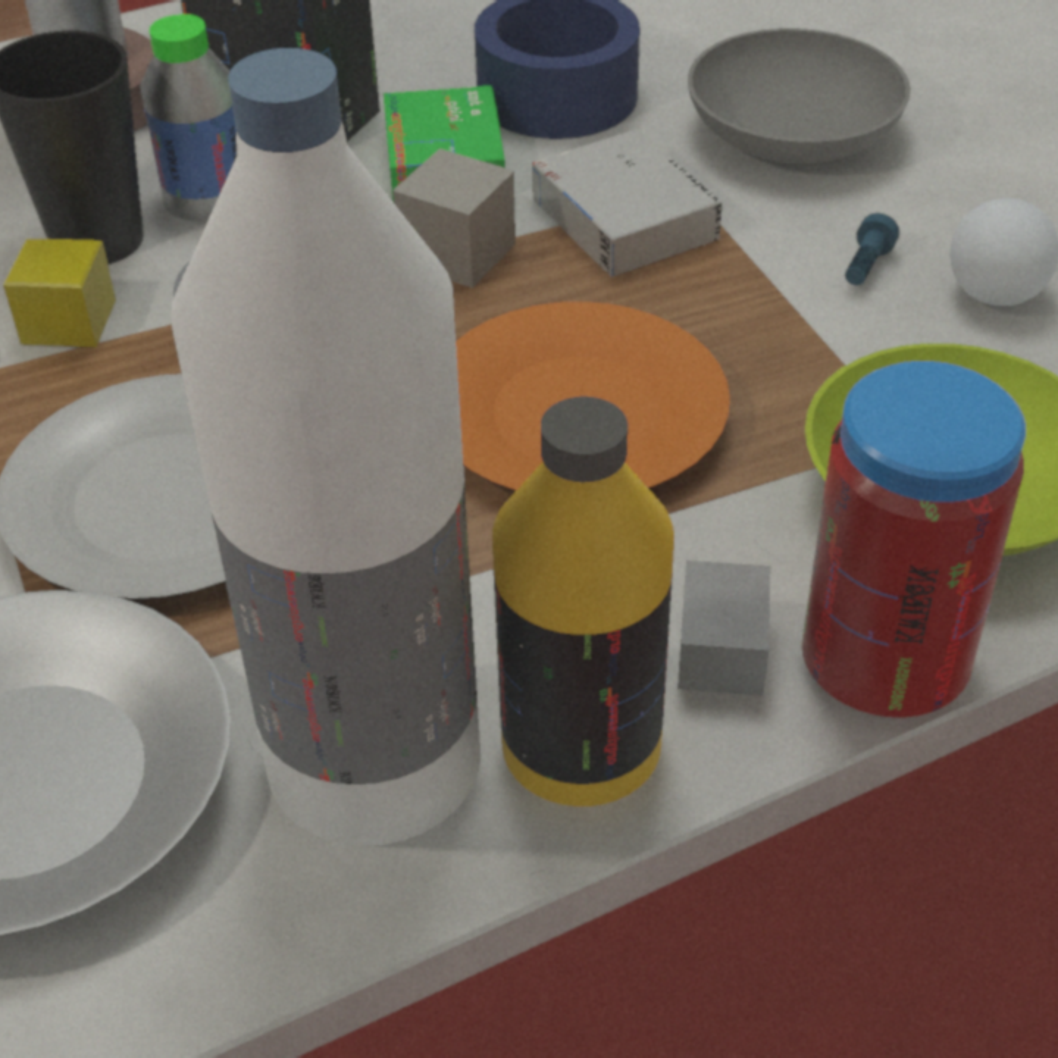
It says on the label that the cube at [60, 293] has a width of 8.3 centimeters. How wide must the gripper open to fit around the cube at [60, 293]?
8.3 centimeters.
